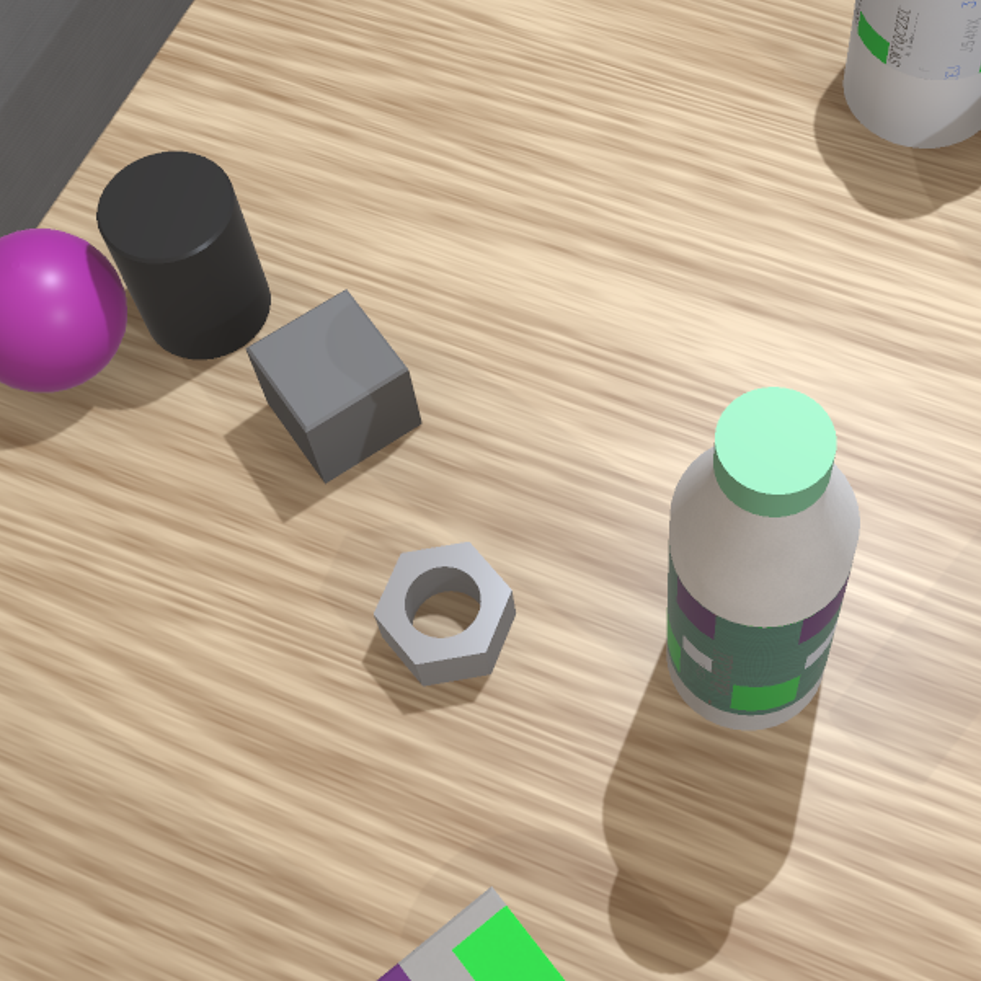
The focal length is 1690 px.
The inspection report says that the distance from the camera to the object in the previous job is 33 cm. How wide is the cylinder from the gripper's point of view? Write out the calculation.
Depth: about 56.5 cm
Opposite edges: (126, 285), (245, 226)
Size in the image = sqrt((245 - 126)^2 + (285 - 226)^2) = 133 px
True size = depth * size in the image / focal length = 56.5 * 133 / 1690 = 4.4 cm
